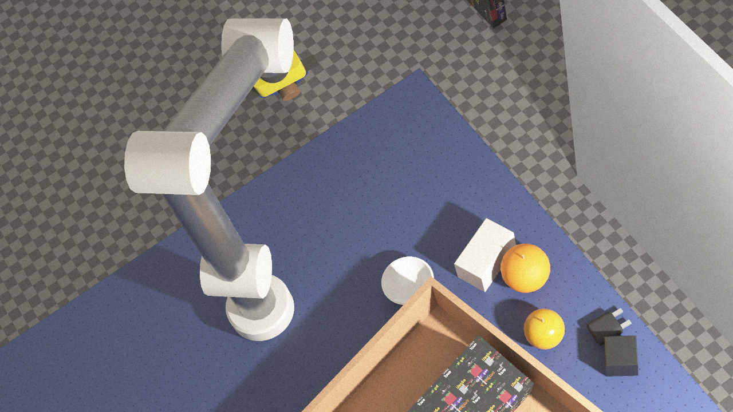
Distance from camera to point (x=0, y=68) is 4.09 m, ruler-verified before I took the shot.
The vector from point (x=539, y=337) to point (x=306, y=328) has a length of 0.45 m.
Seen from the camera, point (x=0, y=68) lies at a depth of 4.09 m.
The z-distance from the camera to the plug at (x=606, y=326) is 2.35 m.
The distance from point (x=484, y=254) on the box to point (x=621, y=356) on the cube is 0.31 m.
